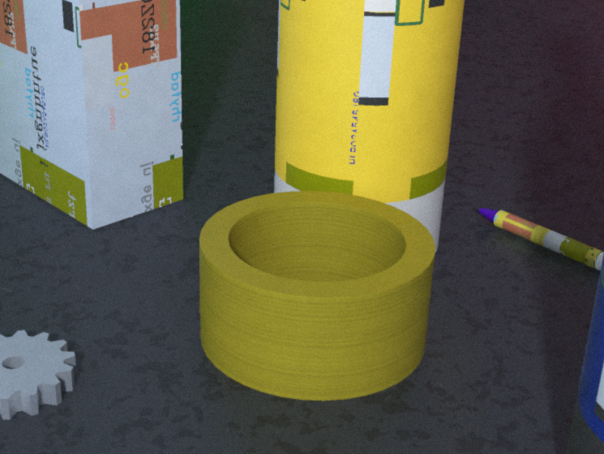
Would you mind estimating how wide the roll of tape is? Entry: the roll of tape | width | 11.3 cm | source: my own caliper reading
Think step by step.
True span ≈ 11.3 cm, as given
Answer: 11.3 cm
